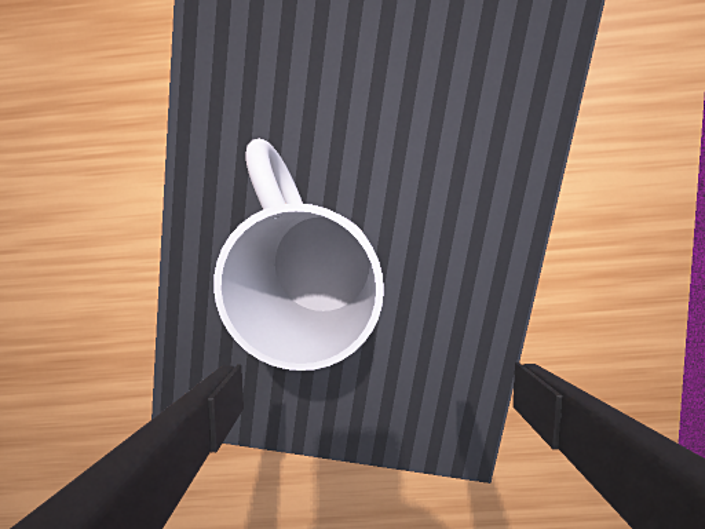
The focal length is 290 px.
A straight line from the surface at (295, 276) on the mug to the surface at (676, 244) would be 25 cm long.
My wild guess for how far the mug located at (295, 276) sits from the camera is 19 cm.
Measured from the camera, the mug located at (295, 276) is 19.1 cm away.
